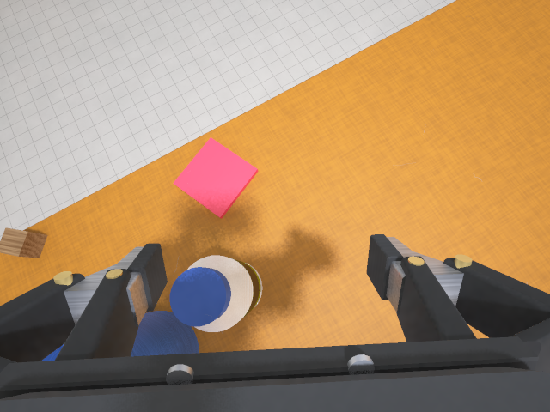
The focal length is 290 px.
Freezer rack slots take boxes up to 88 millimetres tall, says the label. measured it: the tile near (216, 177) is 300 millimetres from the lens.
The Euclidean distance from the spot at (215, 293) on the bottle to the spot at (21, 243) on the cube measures 235 millimetres.
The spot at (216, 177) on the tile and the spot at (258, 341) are 163 millimetres apart.
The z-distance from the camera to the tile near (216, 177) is 300 millimetres.
